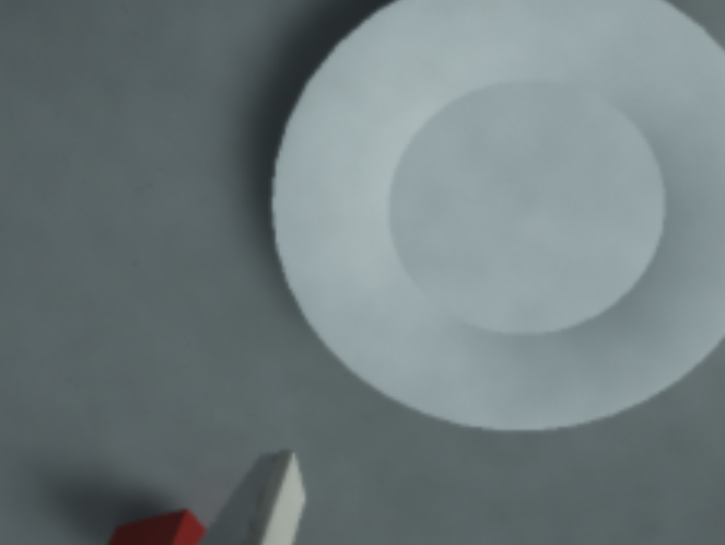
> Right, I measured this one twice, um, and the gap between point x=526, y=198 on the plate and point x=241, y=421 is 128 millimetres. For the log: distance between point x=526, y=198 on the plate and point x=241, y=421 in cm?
12.8 cm.
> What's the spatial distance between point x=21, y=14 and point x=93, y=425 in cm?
About 15.1 cm.
